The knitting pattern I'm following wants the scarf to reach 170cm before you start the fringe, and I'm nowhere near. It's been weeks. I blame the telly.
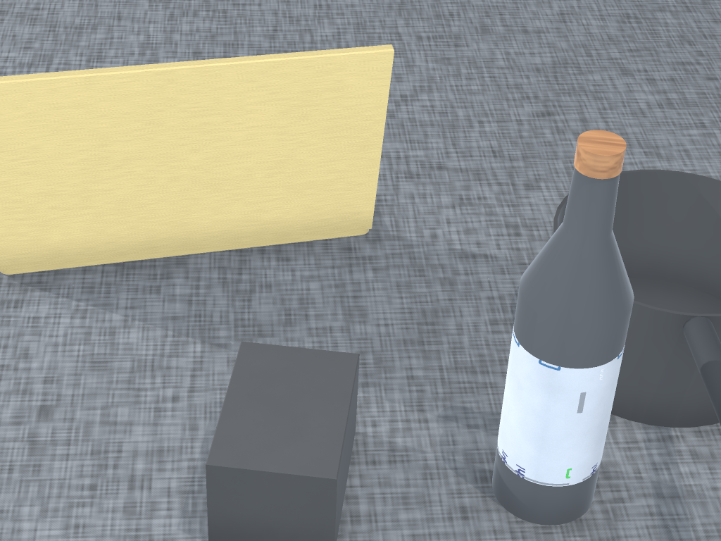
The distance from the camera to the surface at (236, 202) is 120.4cm.
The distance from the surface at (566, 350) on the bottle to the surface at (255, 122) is 37.4cm.
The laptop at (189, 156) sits 115.2cm from the camera.
